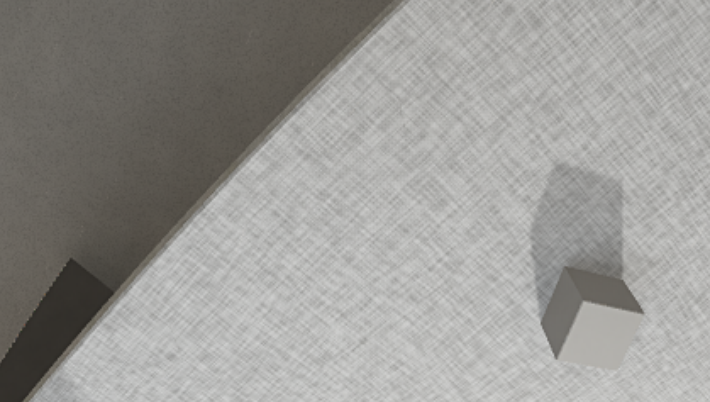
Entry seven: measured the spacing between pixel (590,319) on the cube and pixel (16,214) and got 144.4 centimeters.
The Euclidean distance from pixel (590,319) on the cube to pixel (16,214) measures 144.4 centimeters.
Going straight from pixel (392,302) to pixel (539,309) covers 11.7 centimeters.
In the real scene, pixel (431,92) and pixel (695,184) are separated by 21.7 centimeters, point to point.
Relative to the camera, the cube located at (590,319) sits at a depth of 49.6 centimeters.
